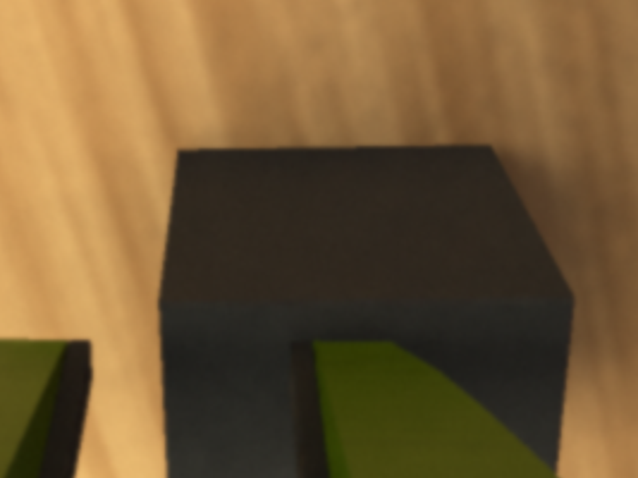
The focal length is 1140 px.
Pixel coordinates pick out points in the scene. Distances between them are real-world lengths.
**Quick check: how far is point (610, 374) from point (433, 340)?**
51 millimeters

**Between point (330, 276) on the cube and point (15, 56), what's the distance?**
45 millimeters

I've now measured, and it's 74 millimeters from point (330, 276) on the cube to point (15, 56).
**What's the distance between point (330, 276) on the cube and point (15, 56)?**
74 millimeters

